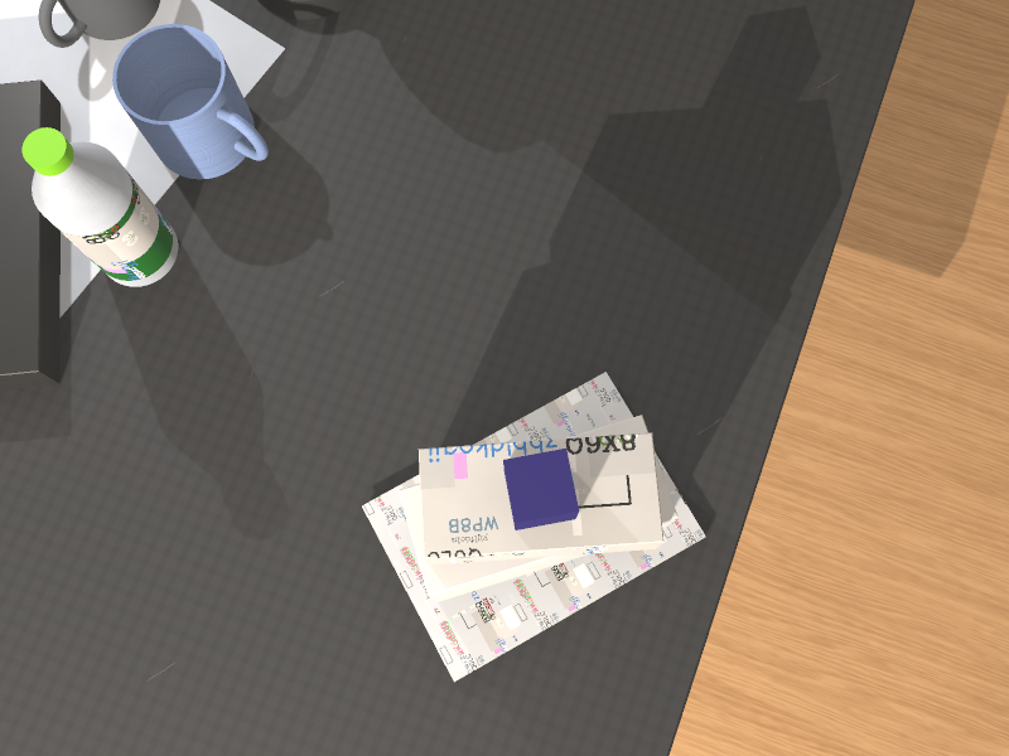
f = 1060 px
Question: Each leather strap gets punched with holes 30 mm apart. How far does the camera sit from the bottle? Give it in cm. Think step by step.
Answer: Actual span ≈ 6.5 cm
Edges: (66, 235), (128, 173)
Span in pixels = sqrt((128 - 66)^2 + (235 - 173)^2) = 88 px
Depth = focal length * actual span / span in pixels = 1060 * 6.5 / 88 = 78.3 cm
